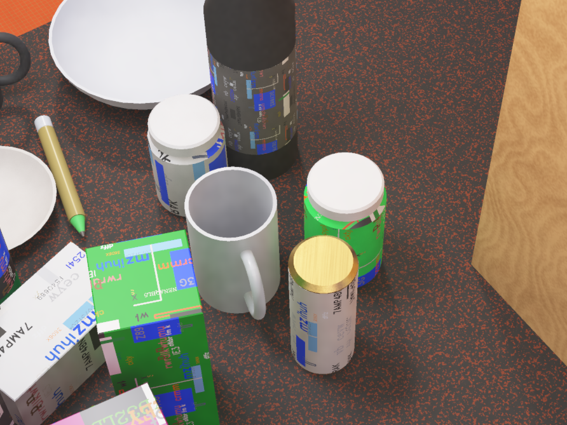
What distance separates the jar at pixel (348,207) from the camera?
37.2 inches
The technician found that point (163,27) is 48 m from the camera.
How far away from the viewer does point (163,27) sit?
About 48.2 inches, going by the photo. Is 48 m a typo?
